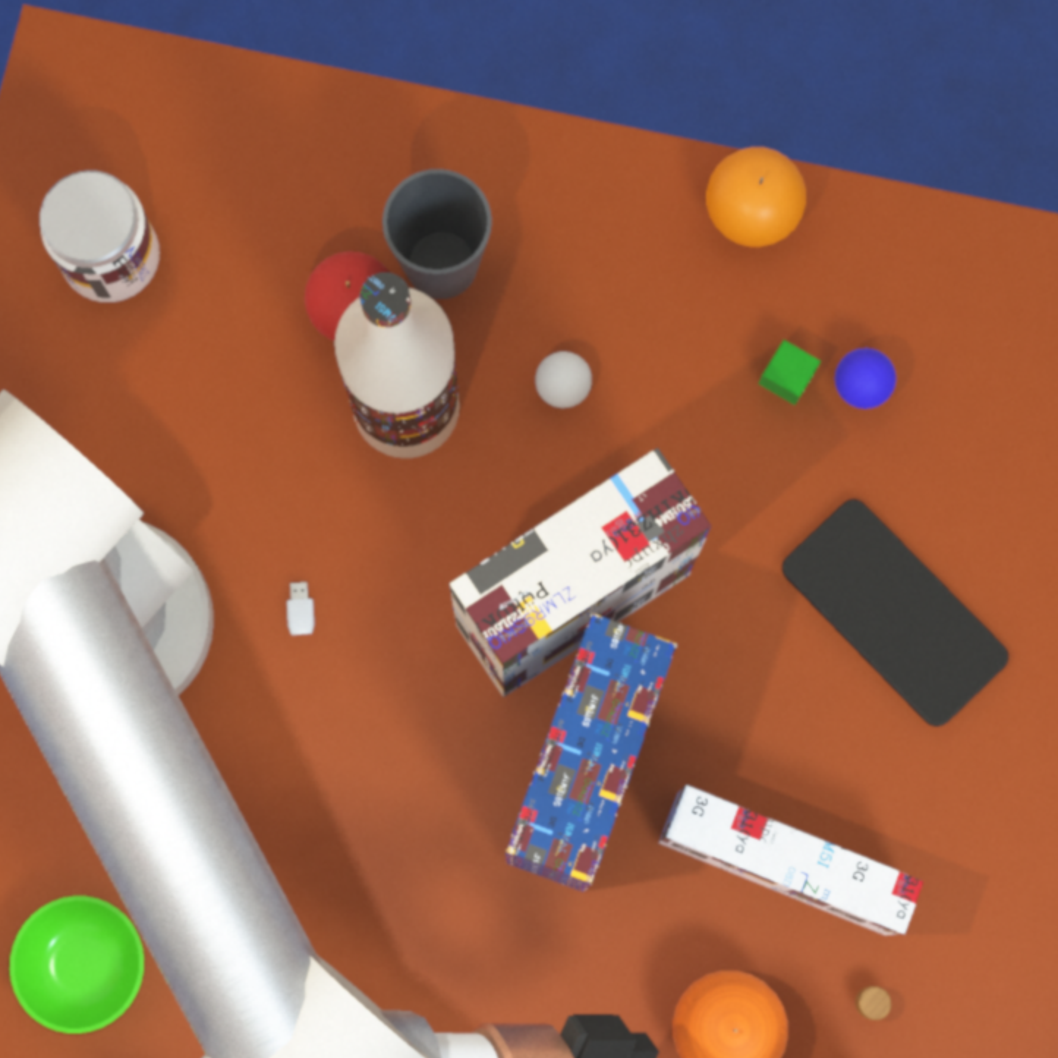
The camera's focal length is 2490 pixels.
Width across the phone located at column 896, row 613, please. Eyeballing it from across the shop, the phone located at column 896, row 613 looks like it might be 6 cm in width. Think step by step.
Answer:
Distance ≈ 173.8 cm
Endpoints: (856, 649), (933, 575)
Size in the image = sqrt((933 - 856)^2 + (649 - 575)^2) = 107 px
Real size = distance * size in the image / focal length = 173.8 * 107 / 2490 = 7.5 cm
